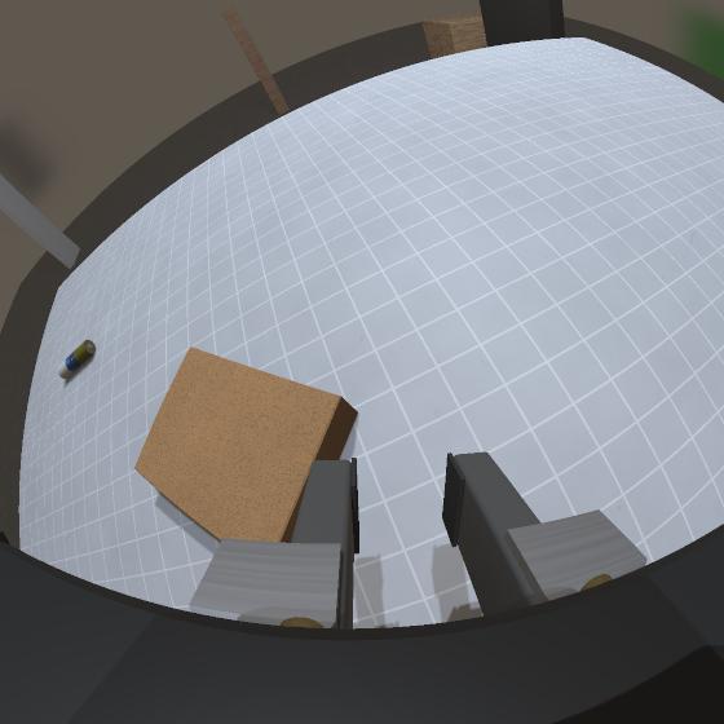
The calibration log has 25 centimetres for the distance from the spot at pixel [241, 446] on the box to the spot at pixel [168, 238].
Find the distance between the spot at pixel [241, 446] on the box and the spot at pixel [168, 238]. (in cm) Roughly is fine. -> 25 centimetres
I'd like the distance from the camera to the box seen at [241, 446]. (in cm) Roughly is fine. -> 13 centimetres
